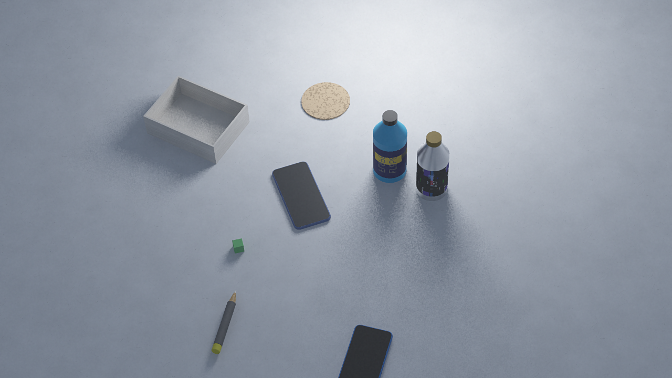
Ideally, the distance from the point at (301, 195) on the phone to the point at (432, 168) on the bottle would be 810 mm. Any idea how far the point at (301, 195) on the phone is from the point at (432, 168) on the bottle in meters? Just about 0.28m.
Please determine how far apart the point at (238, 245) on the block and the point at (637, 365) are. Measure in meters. approx 0.78m
